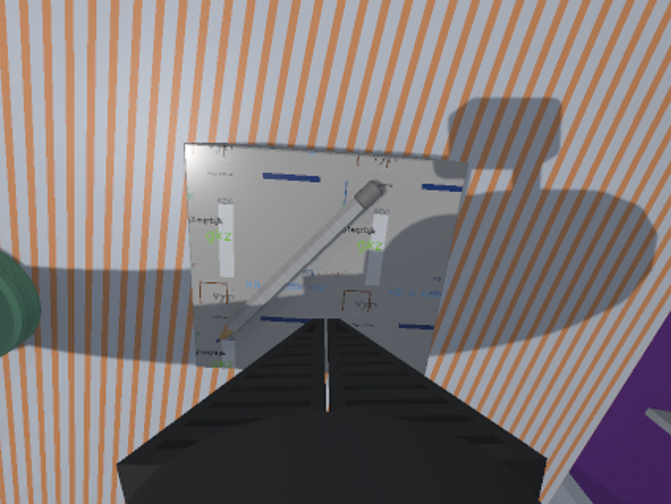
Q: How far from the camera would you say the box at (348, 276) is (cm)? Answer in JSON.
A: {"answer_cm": 16.5}
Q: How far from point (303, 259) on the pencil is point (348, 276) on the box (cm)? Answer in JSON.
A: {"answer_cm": 2.7}
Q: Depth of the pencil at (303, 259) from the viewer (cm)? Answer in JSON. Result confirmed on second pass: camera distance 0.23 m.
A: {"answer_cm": 23}
